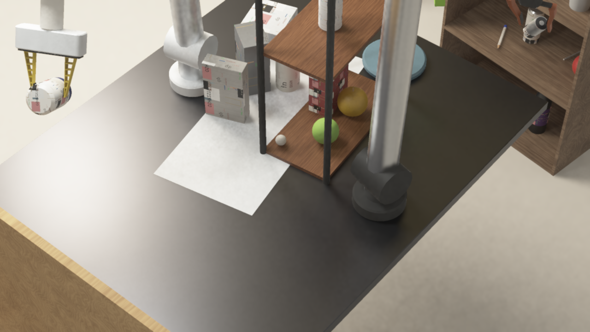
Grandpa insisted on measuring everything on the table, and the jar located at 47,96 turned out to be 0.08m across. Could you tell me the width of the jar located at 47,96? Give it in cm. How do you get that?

True size = 8.0 cm (from the question)
So the width is 8.0 cm.
